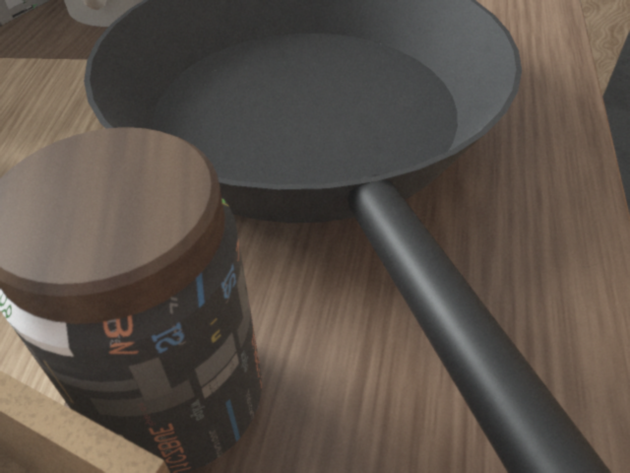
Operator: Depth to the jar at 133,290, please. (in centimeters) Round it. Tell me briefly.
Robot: The jar at 133,290 sits about 13cm away.
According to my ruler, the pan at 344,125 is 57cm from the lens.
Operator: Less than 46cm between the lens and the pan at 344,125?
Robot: No
